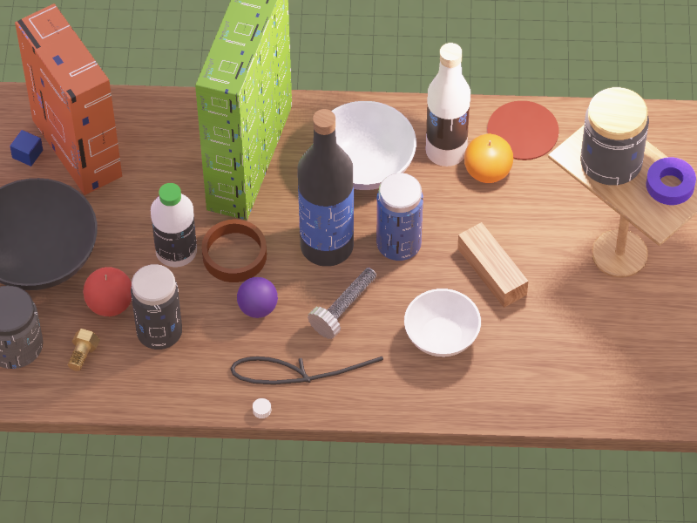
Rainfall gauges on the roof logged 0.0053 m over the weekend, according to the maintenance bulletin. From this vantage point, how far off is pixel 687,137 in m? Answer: ~3.75 m.
